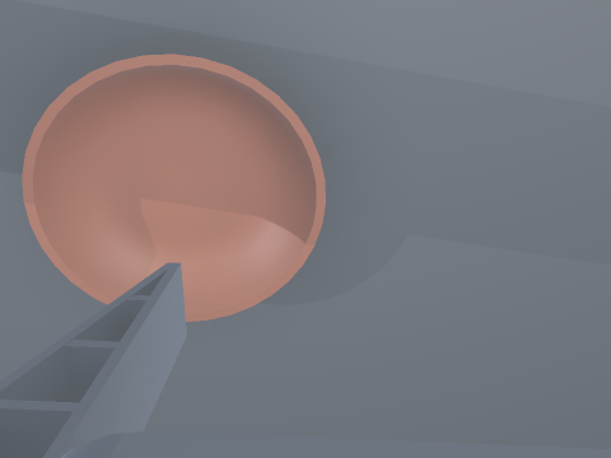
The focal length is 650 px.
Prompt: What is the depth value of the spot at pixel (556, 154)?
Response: Roughly 23.1 cm.

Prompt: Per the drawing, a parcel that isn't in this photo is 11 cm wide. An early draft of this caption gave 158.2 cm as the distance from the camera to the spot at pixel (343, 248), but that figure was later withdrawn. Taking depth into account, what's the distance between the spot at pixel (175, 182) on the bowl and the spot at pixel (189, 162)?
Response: 0.9 cm

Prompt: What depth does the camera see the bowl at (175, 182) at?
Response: That's 21.9 cm.

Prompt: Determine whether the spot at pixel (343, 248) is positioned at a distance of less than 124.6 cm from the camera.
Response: yes

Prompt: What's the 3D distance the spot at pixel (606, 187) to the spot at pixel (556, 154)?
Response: Close to 2.7 cm.

